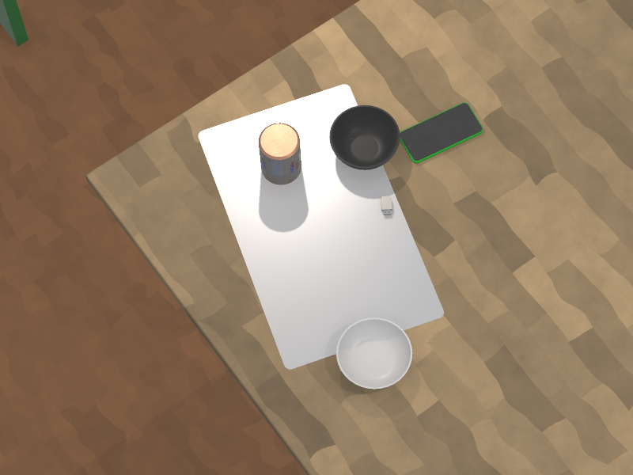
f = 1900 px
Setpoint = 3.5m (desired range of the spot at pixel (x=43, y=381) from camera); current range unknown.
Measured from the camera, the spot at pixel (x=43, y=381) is 4.27m away.
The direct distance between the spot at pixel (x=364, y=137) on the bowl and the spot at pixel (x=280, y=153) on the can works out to 0.2m.
